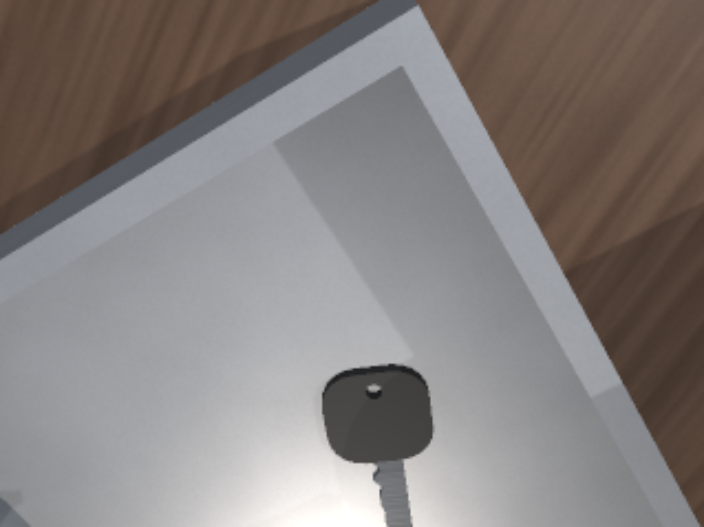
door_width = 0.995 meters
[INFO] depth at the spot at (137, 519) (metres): 0.192
